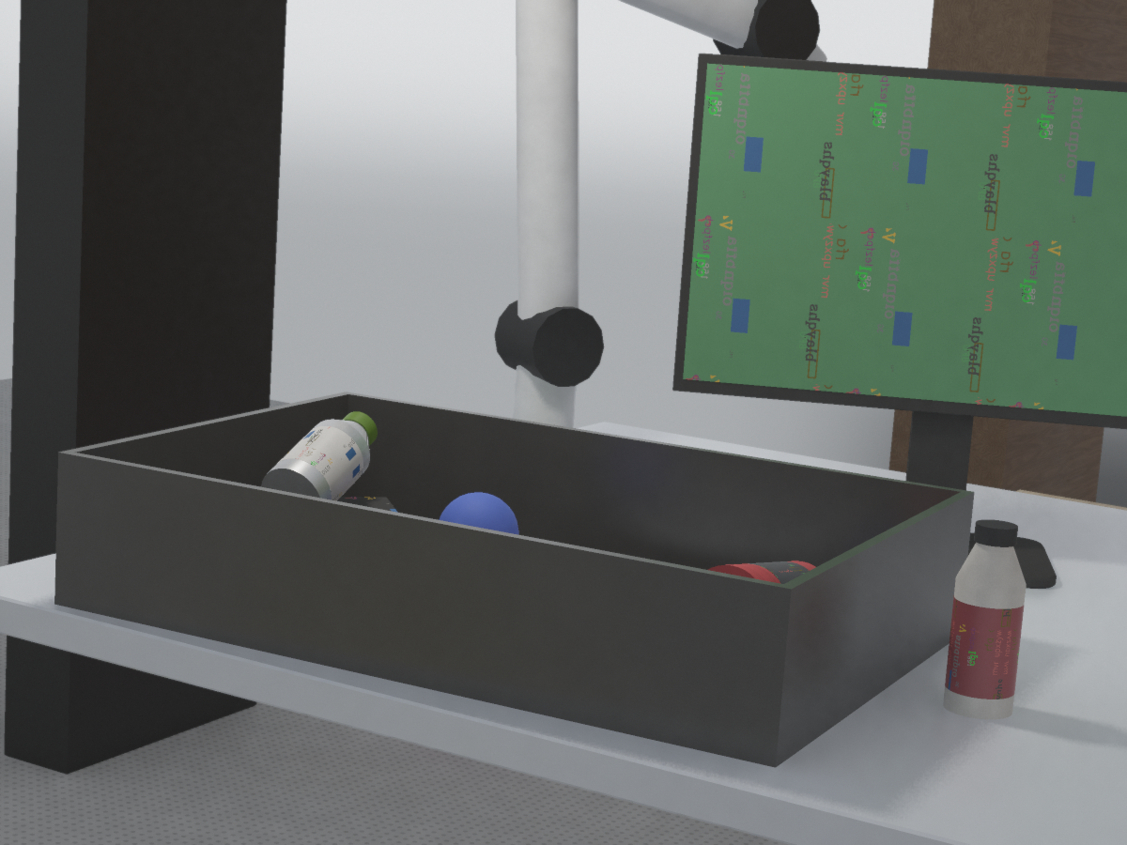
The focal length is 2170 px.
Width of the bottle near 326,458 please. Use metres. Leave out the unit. 0.05
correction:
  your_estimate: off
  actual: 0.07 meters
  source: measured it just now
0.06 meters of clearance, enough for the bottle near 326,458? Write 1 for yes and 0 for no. 0
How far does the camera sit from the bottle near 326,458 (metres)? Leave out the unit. 2.26
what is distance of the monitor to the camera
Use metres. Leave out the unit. 2.7
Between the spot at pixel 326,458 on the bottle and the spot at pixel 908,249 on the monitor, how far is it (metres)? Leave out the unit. 0.84
